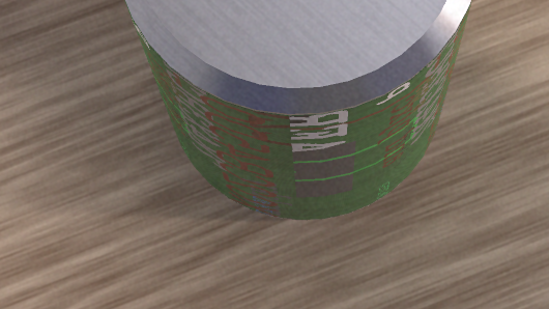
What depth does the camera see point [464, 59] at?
395 mm
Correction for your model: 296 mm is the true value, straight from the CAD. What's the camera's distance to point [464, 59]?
296 mm
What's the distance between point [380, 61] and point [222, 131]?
34 mm
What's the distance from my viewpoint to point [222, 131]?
233 mm
